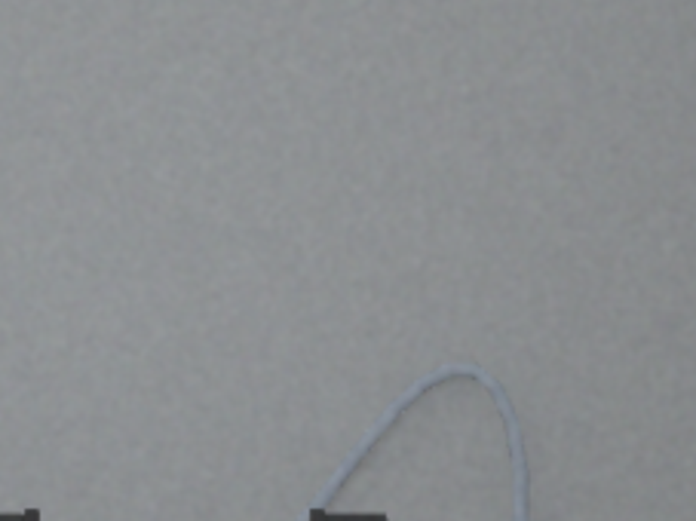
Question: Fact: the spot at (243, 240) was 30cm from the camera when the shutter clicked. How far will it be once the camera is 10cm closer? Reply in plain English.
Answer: That would be 20cm.

